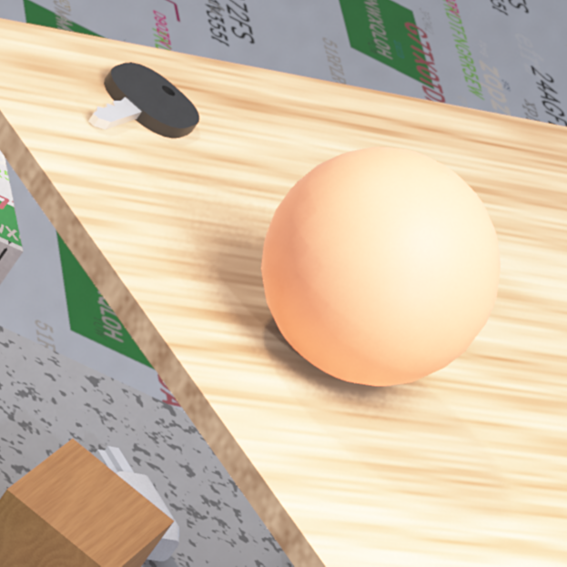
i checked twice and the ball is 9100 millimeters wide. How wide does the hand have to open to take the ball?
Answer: I think there's been a mix-up: it looks like 56 millimeters, not 9100 millimeters.
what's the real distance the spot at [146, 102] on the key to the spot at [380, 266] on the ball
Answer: I'd say 113 millimeters.
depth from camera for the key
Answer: About 1243 millimeters from the camera.
